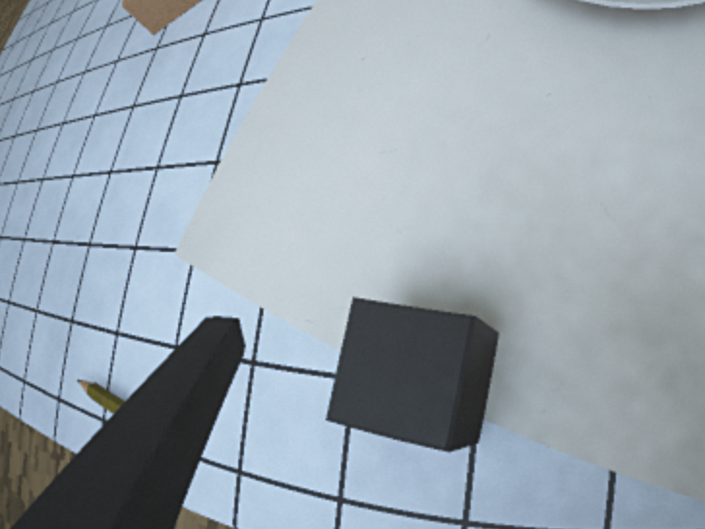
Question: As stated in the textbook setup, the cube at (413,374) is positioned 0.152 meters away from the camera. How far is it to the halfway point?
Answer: 0.076 meters

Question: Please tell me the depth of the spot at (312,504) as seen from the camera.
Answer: 0.199 meters

